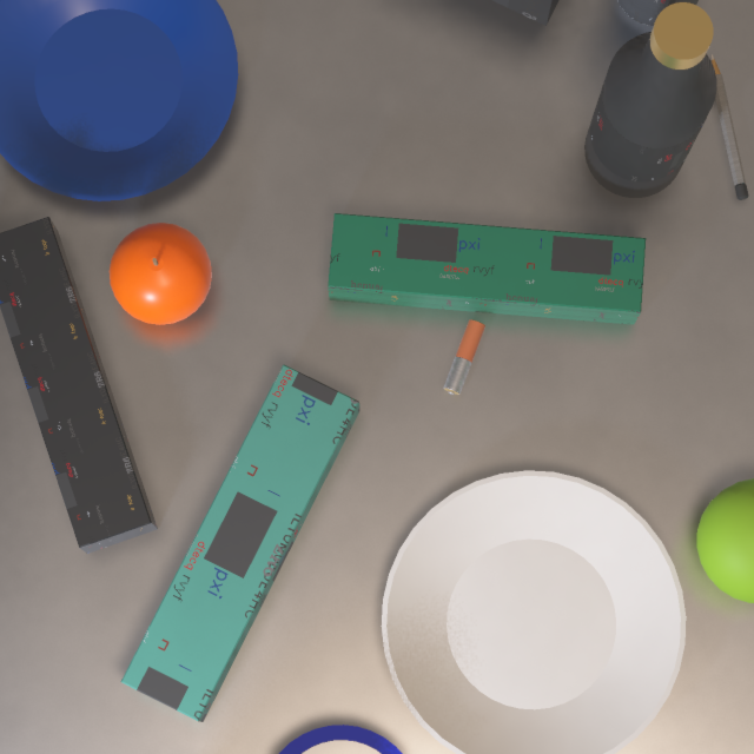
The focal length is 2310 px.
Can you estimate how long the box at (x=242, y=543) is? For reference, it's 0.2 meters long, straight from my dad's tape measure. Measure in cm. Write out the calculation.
Physical size ~ 20.0 cm (your figure)
No estimate is needed, so the answer is 20.0 cm.
